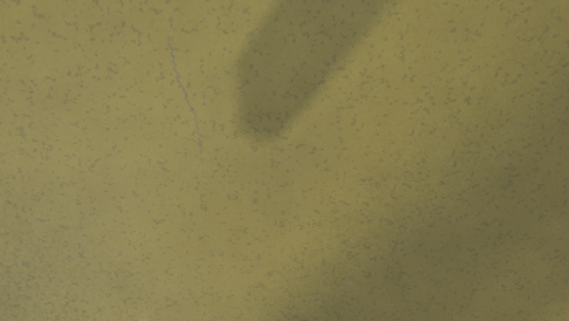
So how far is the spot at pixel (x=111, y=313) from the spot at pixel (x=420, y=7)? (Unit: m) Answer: Around 0.129 m
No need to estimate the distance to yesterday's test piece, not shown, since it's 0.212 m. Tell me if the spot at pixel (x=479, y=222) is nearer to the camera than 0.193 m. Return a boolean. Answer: True
